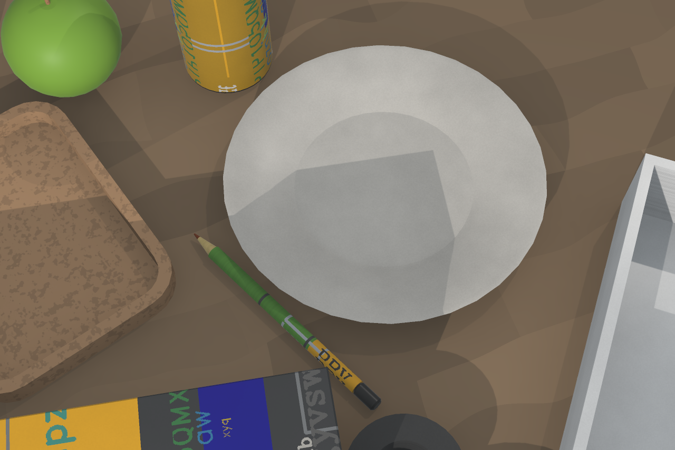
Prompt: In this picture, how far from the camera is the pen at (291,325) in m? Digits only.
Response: 0.517

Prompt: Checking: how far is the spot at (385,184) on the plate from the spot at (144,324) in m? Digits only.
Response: 0.153

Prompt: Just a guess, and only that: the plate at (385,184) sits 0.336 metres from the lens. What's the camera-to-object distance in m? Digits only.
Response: 0.56

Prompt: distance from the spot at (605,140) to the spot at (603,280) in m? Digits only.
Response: 0.093

